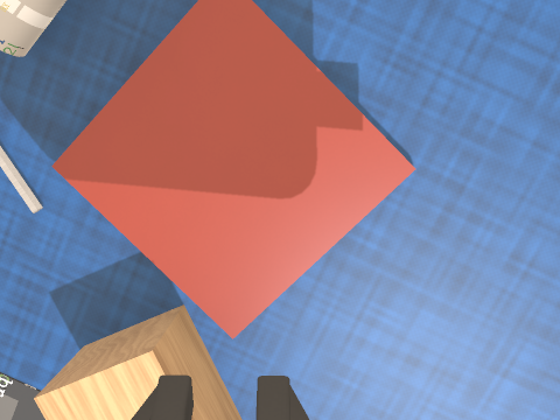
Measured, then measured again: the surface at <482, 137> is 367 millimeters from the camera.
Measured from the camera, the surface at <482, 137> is 367 millimeters away.
